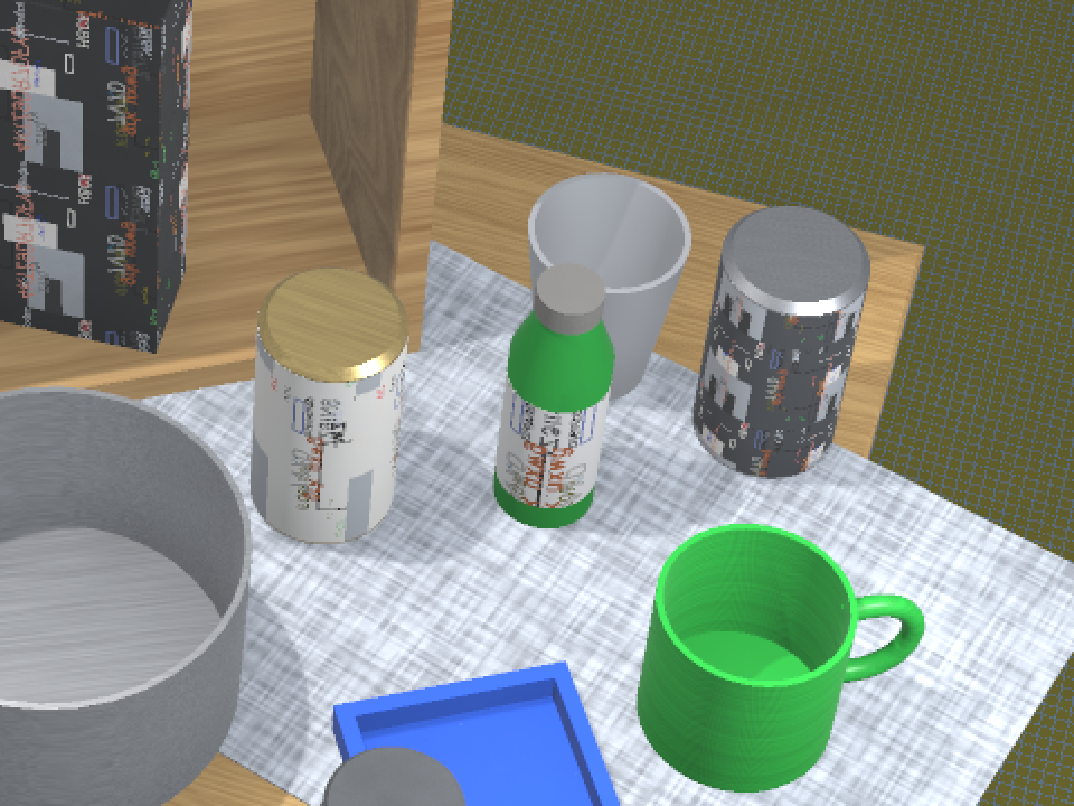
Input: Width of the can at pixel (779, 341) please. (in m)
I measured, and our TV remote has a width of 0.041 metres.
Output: I'd say 0.07 metres.
